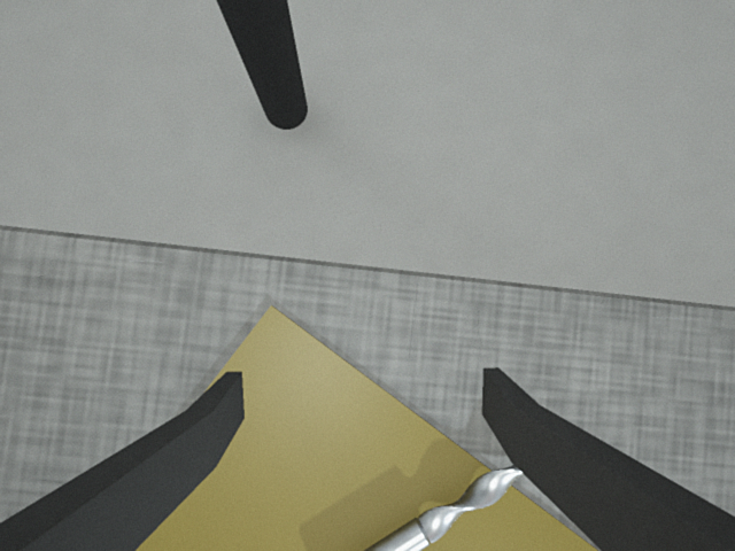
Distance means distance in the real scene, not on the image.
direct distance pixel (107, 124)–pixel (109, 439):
903 millimeters
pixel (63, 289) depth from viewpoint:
163 millimeters
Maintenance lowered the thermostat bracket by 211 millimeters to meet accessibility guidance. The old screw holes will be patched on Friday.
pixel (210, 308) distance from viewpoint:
166 millimeters
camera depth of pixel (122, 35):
873 millimeters
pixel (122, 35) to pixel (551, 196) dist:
961 millimeters
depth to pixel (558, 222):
903 millimeters
